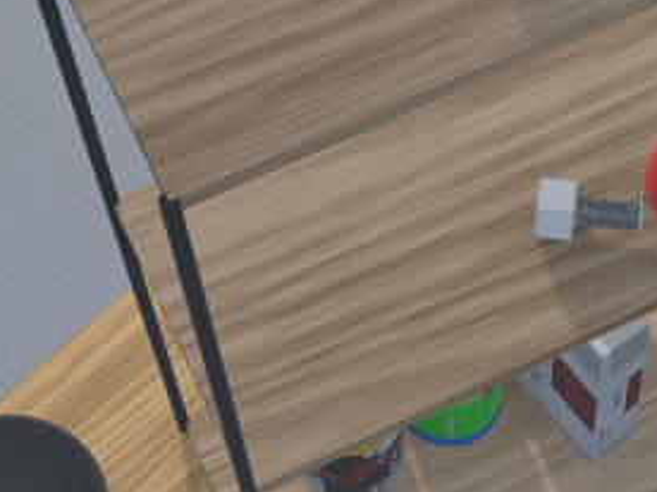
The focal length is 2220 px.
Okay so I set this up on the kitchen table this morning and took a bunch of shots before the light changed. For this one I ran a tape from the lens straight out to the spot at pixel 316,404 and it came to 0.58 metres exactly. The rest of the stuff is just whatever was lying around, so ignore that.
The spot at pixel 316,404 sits 0.58 metres from the camera.
